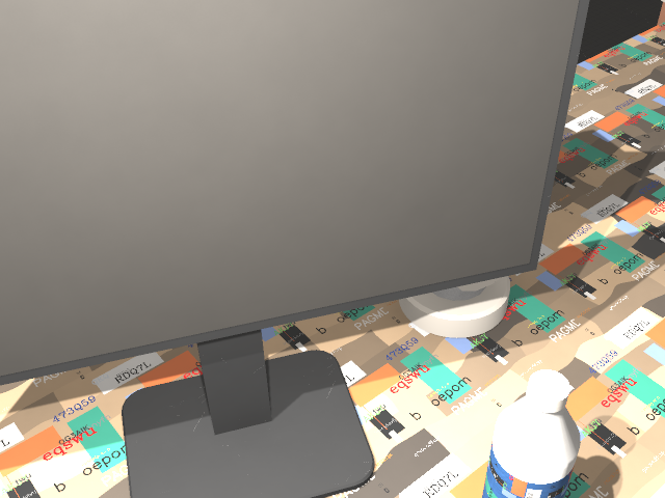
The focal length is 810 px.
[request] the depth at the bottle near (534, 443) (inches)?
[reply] 23.4 inches
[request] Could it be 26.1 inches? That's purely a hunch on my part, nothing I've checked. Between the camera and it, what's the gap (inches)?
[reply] 23.4 inches
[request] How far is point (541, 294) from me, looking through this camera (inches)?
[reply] 36.4 inches
